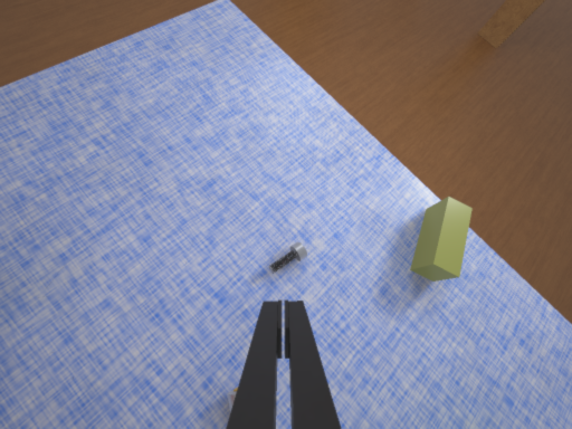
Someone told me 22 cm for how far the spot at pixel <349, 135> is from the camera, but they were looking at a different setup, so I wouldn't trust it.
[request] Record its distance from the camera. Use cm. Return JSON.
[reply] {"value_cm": 29.8}
